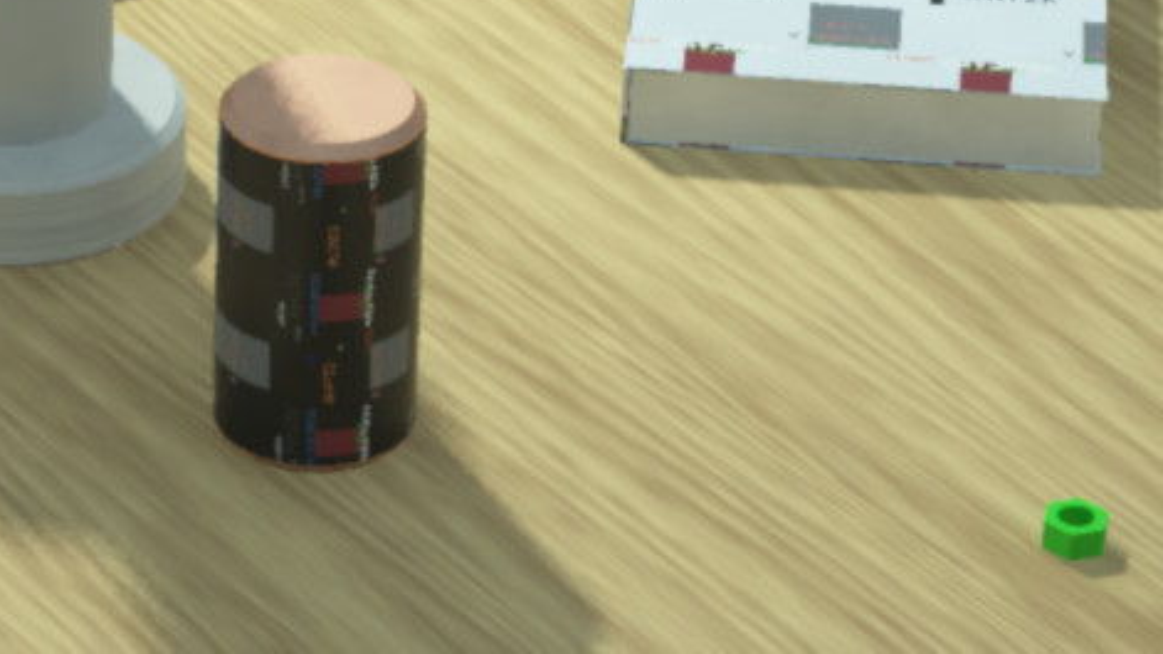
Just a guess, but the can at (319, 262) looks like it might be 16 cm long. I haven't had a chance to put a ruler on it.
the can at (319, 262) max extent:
13 cm.
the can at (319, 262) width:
7 cm.
